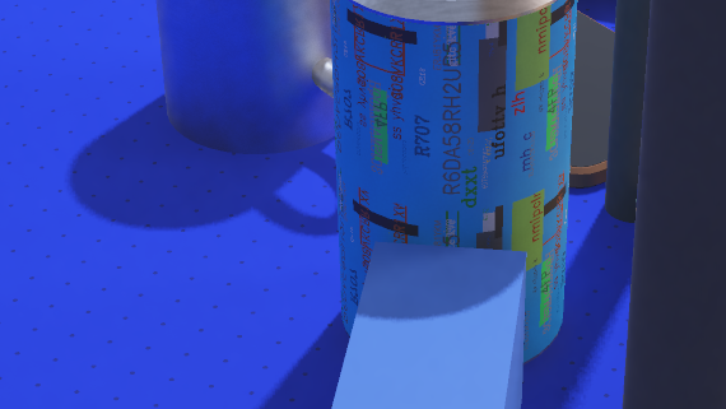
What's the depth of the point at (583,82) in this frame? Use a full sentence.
Along the camera's viewing axis, the point at (583,82) is 0.66 m out.
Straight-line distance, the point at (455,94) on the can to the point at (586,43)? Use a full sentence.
Going straight from the point at (455,94) on the can to the point at (586,43) covers 0.218 m.
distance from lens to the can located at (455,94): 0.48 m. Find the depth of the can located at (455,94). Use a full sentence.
Along the camera's viewing axis, the can located at (455,94) is 0.48 m out.
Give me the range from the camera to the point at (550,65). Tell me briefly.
The point at (550,65) is at a depth of 0.488 m.
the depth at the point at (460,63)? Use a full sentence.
The range from the camera to the point at (460,63) is 0.475 m.
